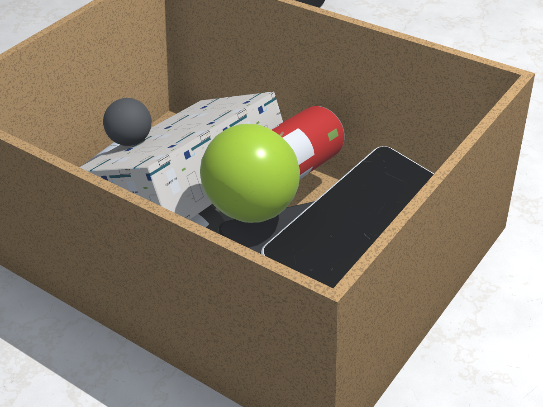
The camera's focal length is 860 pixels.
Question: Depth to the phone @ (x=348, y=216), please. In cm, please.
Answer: ~69.8 centimeters

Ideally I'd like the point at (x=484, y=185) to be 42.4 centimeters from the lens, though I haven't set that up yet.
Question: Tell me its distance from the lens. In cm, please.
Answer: ~69.4 centimeters

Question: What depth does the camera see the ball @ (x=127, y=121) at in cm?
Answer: ~74.9 centimeters

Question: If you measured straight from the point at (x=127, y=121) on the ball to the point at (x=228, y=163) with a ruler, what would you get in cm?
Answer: ~14.3 centimeters

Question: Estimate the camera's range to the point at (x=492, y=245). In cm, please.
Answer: ~79.1 centimeters

